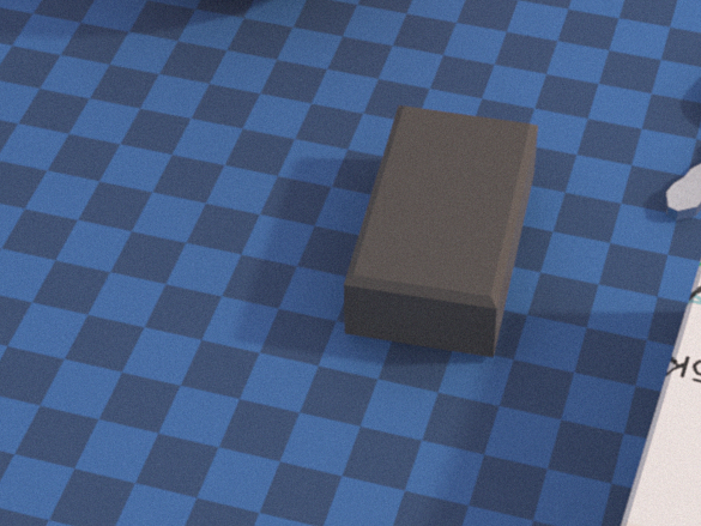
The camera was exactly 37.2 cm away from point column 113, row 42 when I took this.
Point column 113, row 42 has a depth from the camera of 37.2 cm.
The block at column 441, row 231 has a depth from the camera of 31.3 cm.
